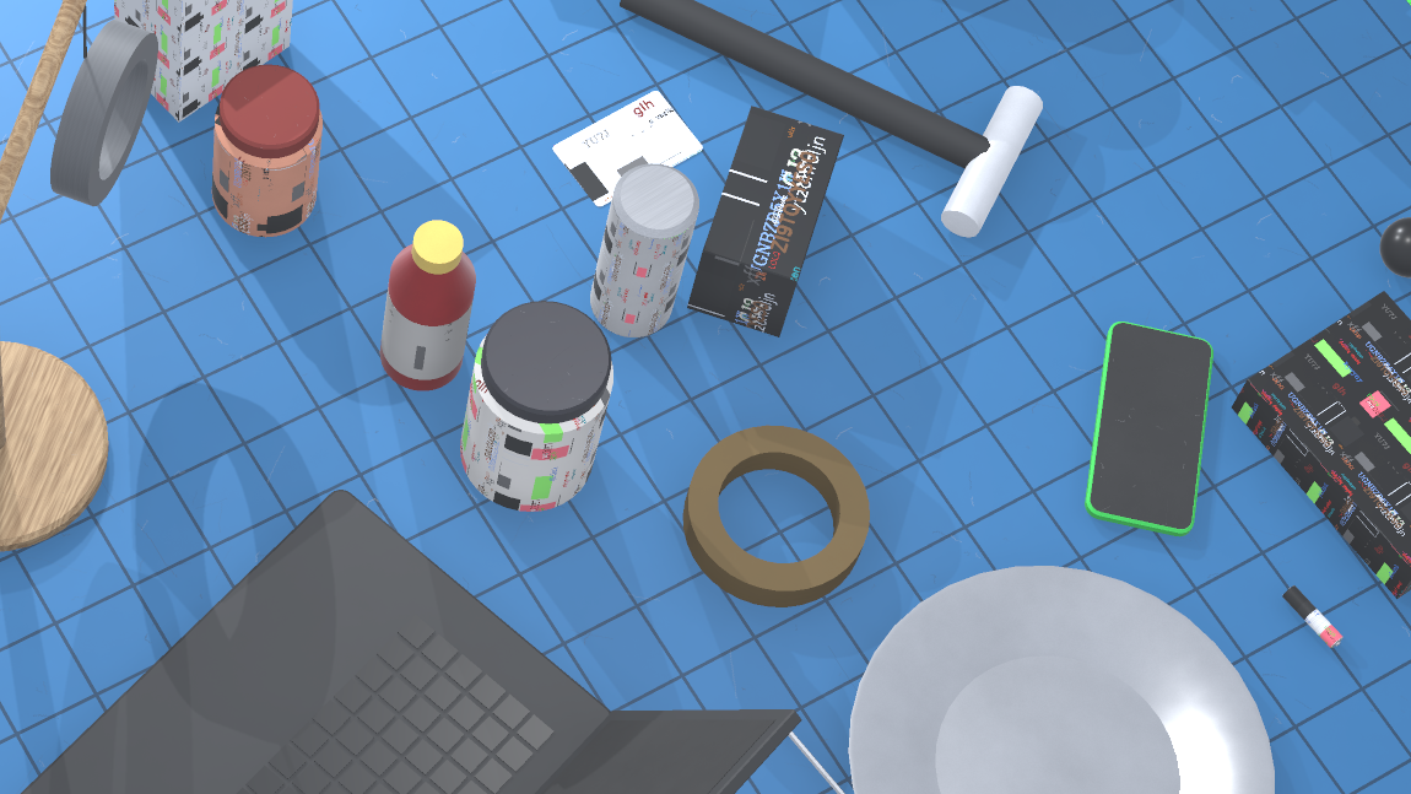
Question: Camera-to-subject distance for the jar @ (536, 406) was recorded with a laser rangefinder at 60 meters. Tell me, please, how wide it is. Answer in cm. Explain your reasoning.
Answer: 60 meters can't be right, so I'll go by the picture.
Depth ~ 218.6 cm
Opposite edges: (470, 389), (603, 423)
Size in the image = sqrt((603 - 470)**2 + (423 - 389)**2) = 137 px
Focal length ~ 3680 px
Actual size = depth * size in the image / focal length = 218.6 * 137 / 3680 = 8.1 cm
